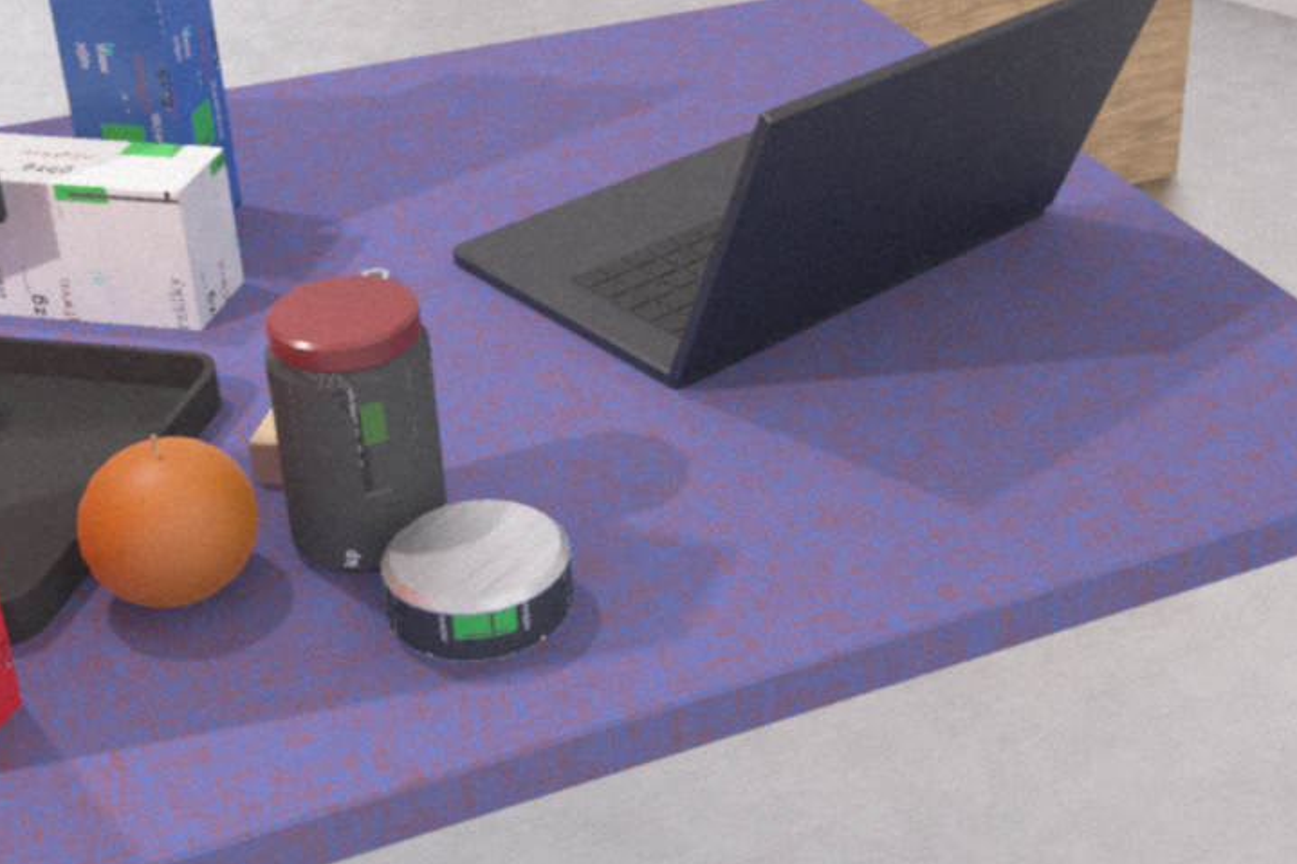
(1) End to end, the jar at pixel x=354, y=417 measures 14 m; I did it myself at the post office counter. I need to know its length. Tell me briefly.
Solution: Roughly 14 cm. The 14 m figure must have the wrong number or unit.
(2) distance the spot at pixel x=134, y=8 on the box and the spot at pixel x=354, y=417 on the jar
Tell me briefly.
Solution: Looks like 40 cm.
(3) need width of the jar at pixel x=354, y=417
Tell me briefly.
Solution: Roughly 7 cm.
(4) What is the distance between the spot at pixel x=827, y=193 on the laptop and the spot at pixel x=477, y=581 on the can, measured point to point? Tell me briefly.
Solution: Somewhere around 29 cm.
